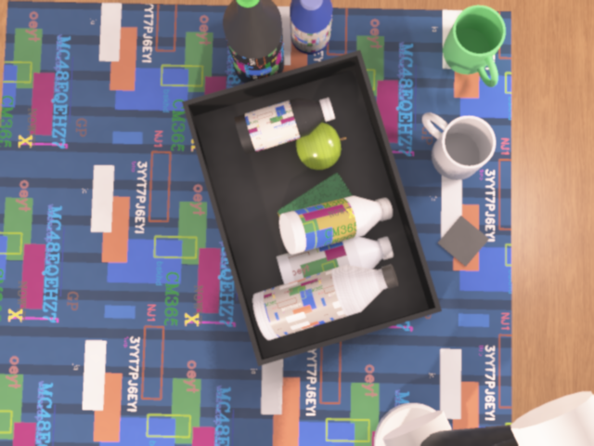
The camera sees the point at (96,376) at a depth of 1.32 meters.
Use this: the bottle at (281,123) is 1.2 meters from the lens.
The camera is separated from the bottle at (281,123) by 1.2 meters.
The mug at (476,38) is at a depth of 1.31 meters.
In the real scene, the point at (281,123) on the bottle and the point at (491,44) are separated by 0.33 meters, point to point.
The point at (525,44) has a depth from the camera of 2.09 meters.
